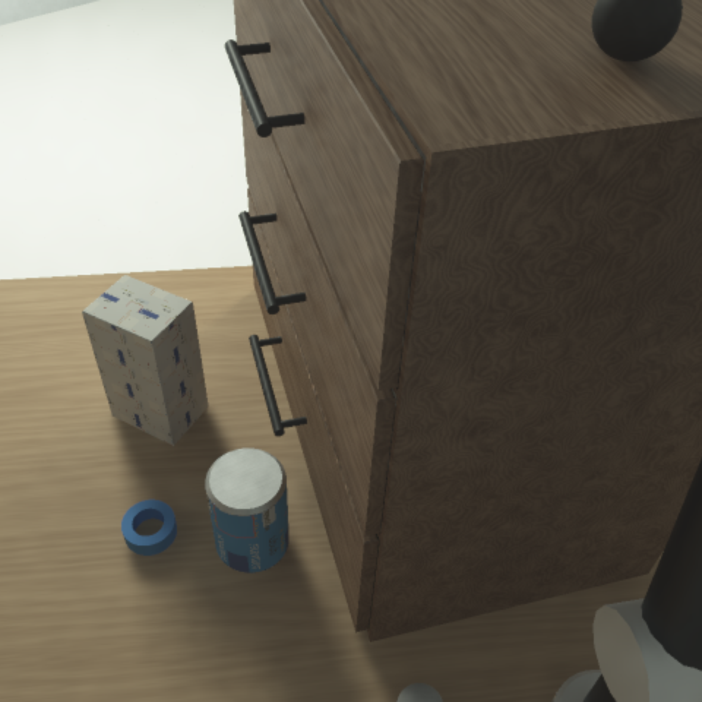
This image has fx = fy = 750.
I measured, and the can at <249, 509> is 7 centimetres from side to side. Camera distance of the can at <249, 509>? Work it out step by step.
Real span = 7.0 cm, as given
Edge pixels: (210, 513), (287, 508)
Apparent span = sqrt((287 - 210)^2 + (513 - 508)^2) = 77 px
Distance from the camera = focal length * real span / apparent span = 750 * 7.0 / 77 = 68.2 cm
